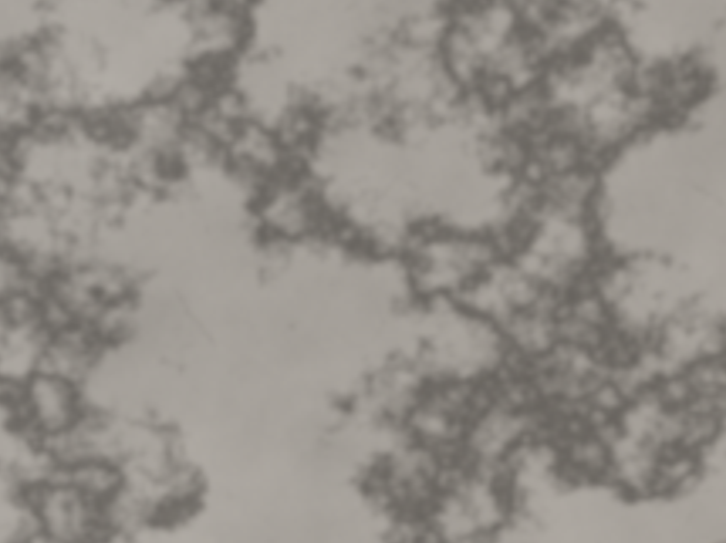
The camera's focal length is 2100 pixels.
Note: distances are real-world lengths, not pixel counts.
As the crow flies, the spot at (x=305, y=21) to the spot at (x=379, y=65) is 19 mm.
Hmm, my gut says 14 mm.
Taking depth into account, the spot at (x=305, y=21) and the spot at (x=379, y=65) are 19 mm apart.
